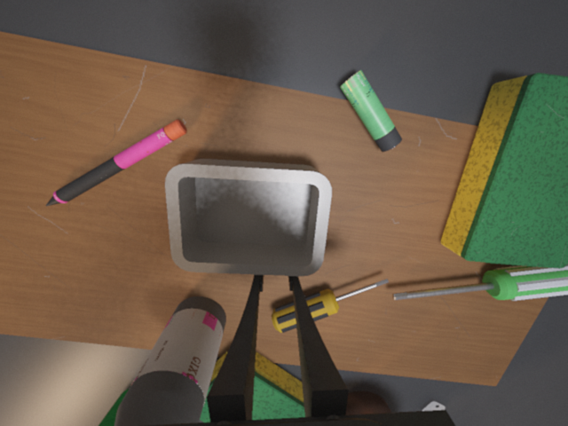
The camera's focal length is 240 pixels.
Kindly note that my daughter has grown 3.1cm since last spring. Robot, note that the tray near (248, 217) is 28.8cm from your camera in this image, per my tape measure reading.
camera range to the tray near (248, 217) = 28.8cm.
